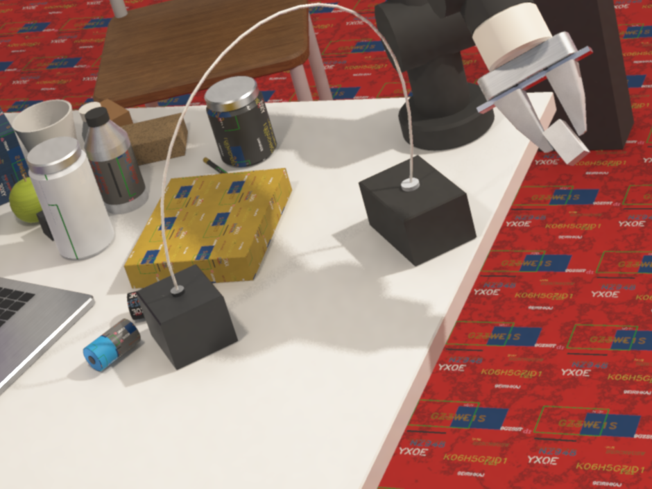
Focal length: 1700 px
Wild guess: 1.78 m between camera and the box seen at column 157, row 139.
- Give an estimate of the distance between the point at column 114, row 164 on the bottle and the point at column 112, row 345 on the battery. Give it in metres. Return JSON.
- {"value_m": 0.34}
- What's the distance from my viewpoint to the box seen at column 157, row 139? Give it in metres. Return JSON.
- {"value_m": 2.31}
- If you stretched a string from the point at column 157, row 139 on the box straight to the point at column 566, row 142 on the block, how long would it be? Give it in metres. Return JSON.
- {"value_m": 0.76}
